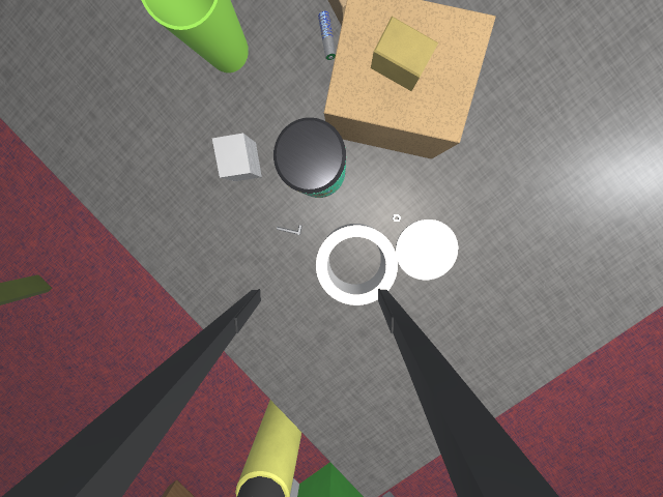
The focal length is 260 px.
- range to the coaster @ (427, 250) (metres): 0.375
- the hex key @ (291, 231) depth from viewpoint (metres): 0.38
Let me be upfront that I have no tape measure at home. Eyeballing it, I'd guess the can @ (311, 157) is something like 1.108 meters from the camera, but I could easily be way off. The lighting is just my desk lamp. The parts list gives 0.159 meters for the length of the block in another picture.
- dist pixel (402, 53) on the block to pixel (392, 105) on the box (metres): 0.045
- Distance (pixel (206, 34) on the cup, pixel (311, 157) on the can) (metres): 0.168
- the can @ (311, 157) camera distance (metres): 0.261
